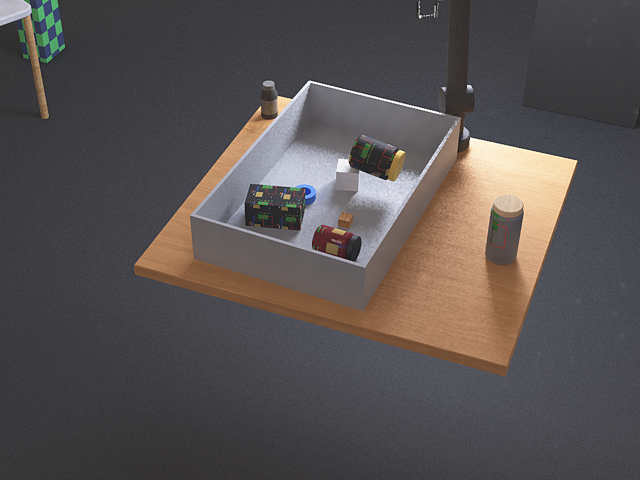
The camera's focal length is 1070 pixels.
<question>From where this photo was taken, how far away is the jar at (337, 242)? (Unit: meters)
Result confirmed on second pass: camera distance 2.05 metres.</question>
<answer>2.05 metres</answer>
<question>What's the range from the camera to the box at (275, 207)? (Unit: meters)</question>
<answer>Around 2.12 metres</answer>
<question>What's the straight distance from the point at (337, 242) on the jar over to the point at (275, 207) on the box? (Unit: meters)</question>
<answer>Around 0.16 metres</answer>
